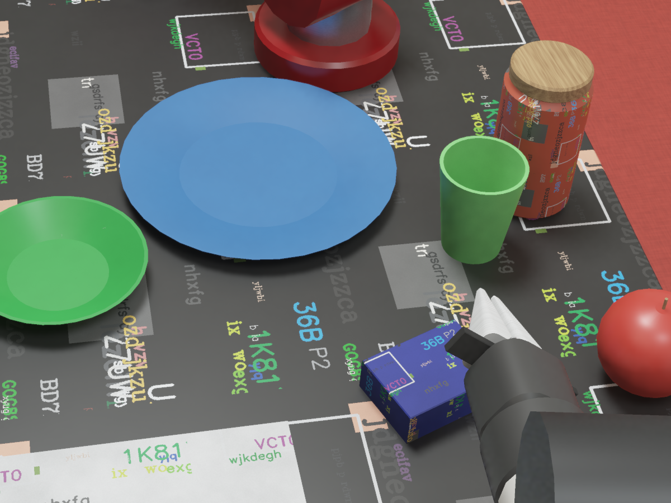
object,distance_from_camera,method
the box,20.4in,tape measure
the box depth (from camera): 20.4in
